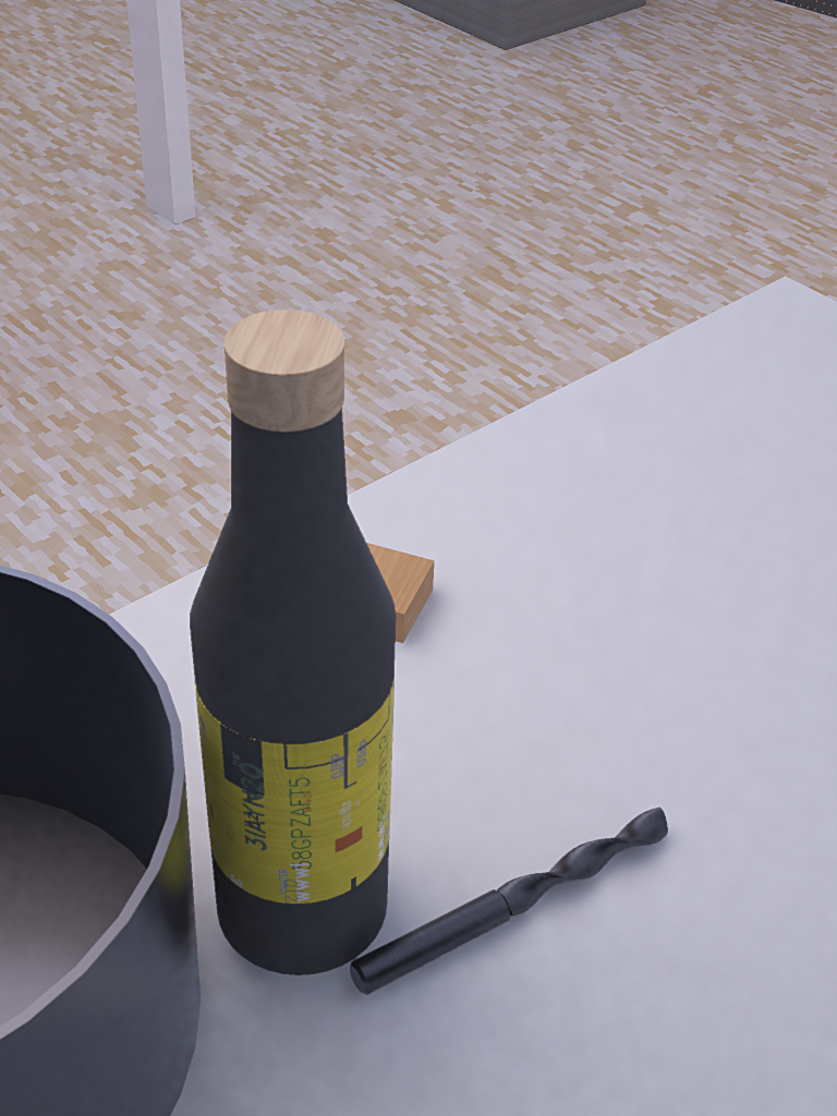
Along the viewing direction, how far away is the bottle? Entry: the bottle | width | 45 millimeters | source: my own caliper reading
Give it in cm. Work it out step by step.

Real size = 4.5 cm (given)
Opposite edges: (191, 642), (395, 642)
Size in pixels = 395 - 191 = 204 px
Focal length: about 1460 px
Distance = focal length * real size / size in pixels = 1460 * 4.5 / 204 = 32.2 cm
